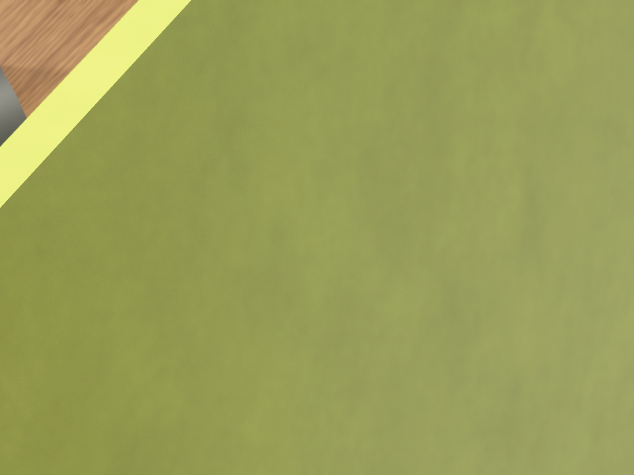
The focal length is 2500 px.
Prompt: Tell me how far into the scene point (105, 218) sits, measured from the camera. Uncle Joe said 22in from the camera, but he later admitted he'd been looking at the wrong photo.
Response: 34.4in

